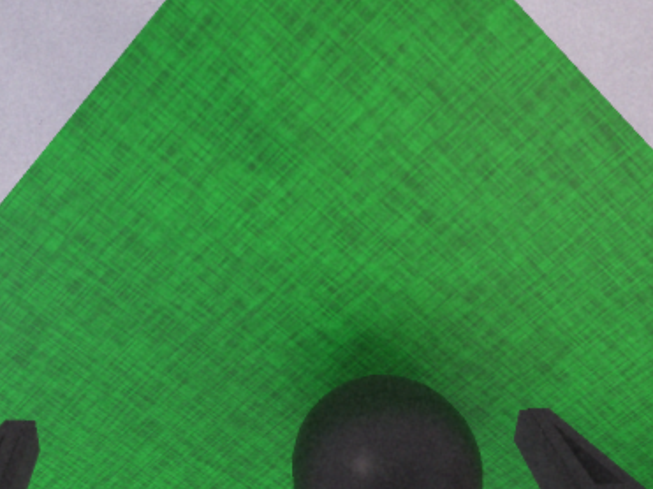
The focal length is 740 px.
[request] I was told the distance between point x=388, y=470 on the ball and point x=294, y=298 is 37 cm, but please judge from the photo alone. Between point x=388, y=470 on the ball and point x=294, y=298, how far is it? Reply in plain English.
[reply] That's roughly 7 cm.
